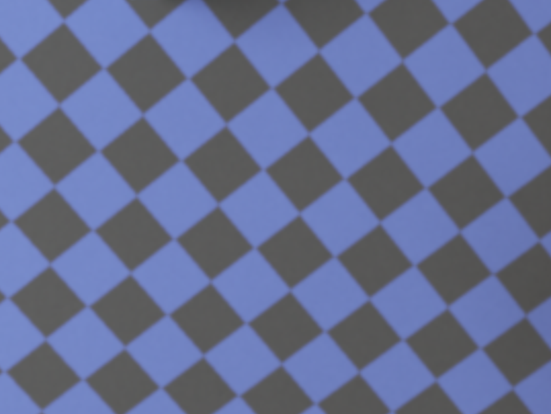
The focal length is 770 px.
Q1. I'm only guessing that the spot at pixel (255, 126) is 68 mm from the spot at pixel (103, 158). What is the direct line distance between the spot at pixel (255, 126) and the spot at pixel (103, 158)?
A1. 51 mm

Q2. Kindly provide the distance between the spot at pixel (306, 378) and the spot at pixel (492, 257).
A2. 77 mm

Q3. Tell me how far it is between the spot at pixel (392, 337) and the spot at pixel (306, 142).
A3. 74 mm

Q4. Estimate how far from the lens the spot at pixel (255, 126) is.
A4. 251 mm

